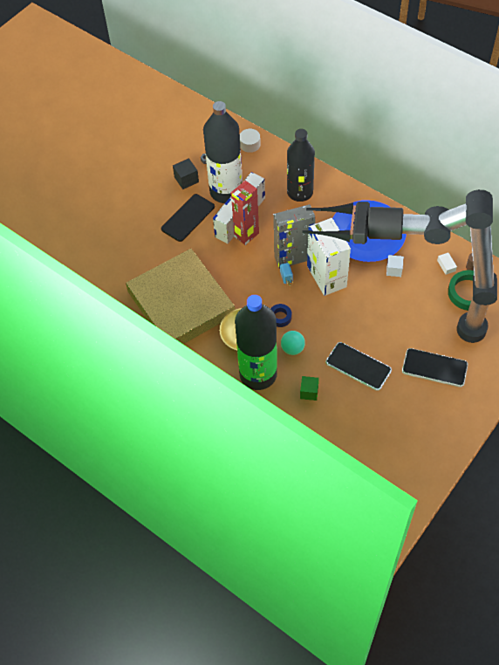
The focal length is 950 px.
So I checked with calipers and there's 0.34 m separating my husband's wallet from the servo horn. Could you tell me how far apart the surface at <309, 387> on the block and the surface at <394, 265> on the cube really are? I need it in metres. 0.4
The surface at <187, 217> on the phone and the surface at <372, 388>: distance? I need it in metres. 0.7
